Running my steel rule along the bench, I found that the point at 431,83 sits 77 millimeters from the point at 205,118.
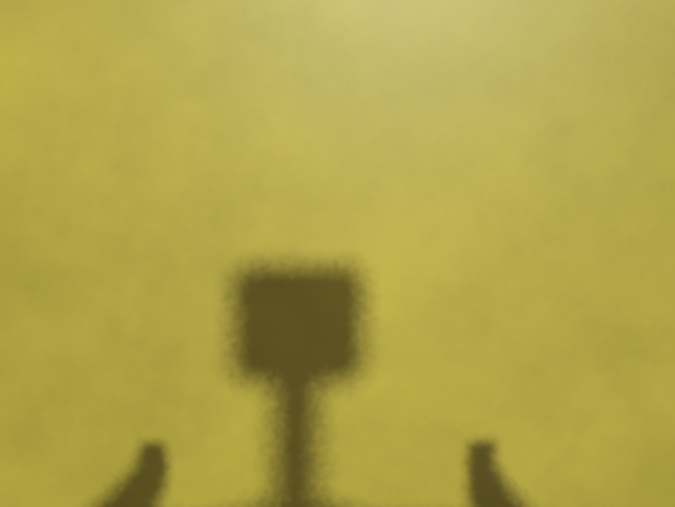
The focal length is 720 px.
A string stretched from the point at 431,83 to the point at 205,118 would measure 77 millimeters.
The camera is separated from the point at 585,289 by 256 millimeters.
